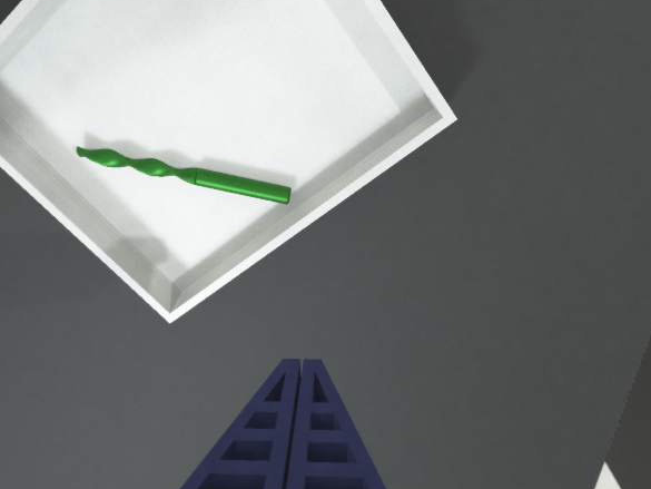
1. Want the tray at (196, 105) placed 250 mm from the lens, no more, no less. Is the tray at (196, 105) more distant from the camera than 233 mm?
No
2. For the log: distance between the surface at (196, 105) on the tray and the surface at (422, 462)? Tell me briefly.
It's about 225 mm.
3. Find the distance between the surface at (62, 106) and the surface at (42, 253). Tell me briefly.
72 mm
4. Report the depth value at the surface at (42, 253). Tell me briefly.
Roughly 225 mm.
